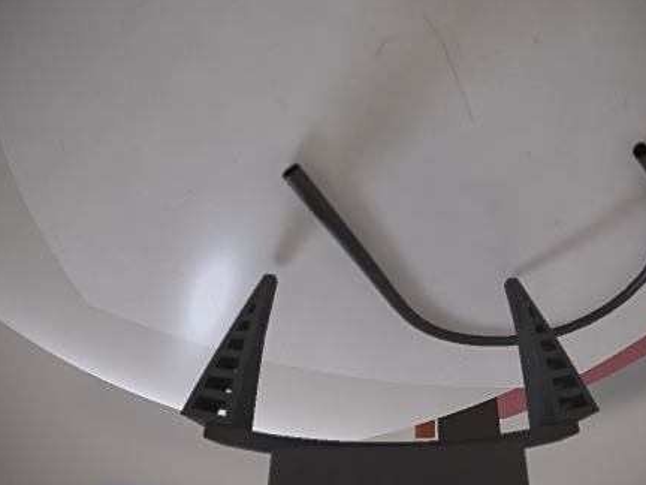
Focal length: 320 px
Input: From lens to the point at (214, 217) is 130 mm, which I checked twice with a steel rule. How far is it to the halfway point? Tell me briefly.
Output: It works out to 65 mm.
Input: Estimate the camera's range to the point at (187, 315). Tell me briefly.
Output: It's 209 mm away.
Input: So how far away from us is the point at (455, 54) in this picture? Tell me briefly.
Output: The camera is 69 mm from the point at (455, 54).
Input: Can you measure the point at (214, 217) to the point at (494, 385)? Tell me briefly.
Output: It comes to 290 mm.
